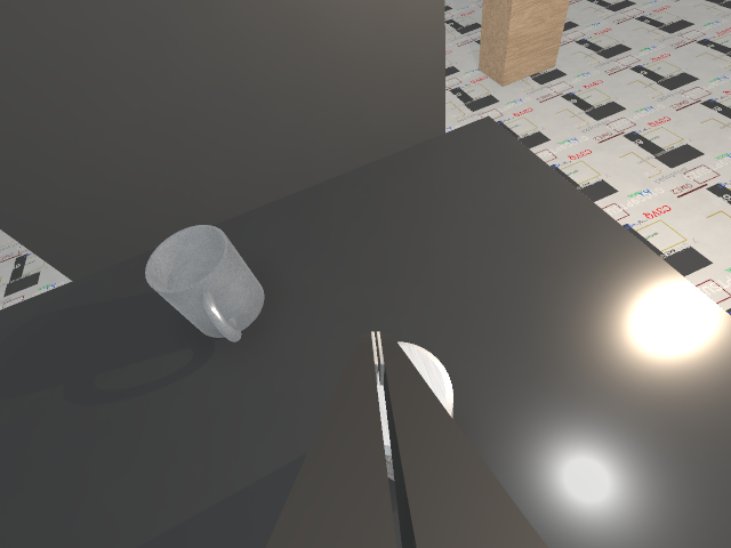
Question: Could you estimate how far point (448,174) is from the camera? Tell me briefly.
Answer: 494 millimetres, roughly.

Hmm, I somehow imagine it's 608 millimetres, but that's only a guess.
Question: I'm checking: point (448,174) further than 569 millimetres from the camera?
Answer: No

